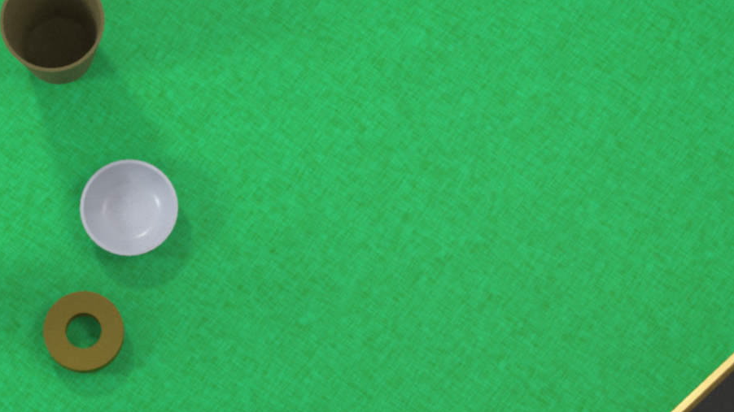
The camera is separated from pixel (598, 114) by 3.1 meters.
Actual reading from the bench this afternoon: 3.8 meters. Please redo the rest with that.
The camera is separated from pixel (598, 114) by 3.8 meters.
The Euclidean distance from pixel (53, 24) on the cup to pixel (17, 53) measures 0.1 meters.
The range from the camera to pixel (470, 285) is 3.8 meters.
